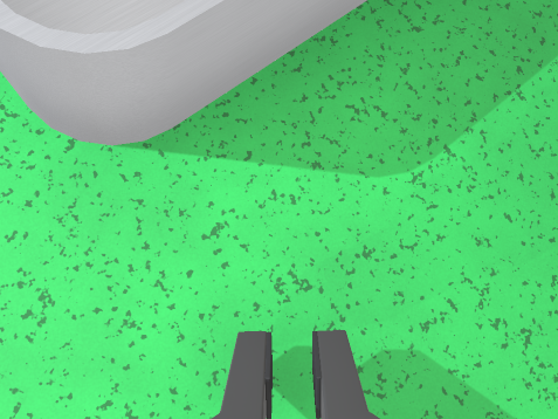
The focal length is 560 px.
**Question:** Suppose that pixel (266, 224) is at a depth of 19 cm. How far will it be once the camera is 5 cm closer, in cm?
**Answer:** 14 cm

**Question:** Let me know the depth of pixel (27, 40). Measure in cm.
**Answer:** around 13.5 cm

